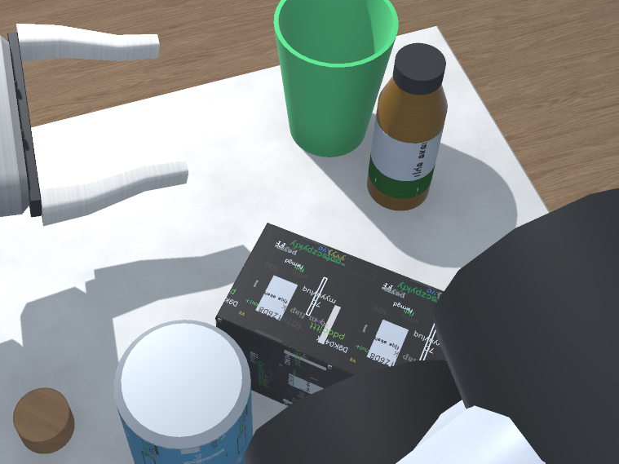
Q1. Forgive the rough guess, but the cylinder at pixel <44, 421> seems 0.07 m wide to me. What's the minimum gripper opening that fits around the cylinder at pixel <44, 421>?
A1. 0.03 m.

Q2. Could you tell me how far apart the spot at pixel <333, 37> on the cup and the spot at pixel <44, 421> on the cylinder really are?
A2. 0.32 m.

